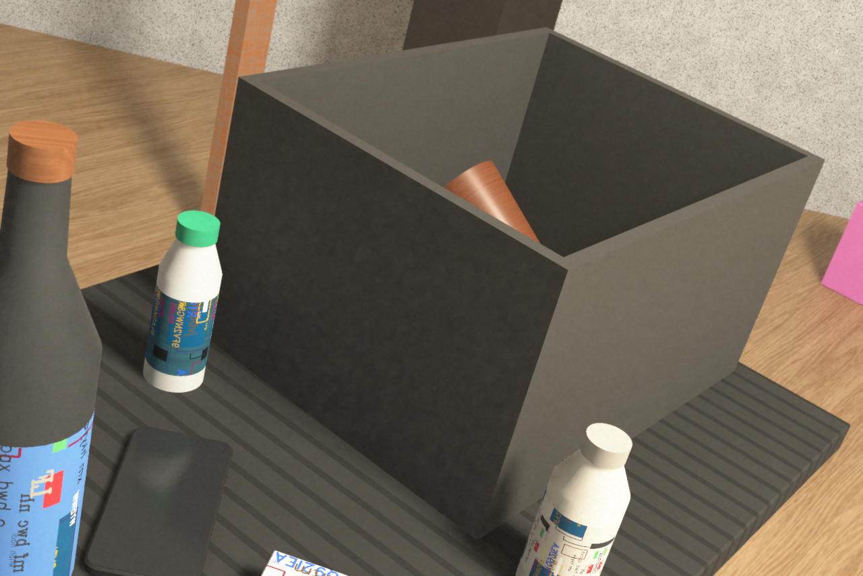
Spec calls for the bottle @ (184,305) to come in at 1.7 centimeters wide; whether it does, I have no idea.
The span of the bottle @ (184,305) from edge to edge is 4.4 centimeters.
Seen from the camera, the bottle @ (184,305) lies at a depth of 89.1 centimeters.
